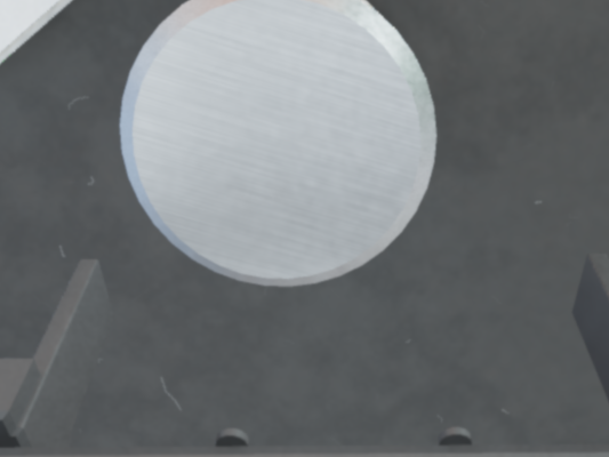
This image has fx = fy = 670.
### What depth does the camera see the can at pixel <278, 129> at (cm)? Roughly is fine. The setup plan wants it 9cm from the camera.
15cm

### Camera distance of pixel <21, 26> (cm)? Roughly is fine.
24cm

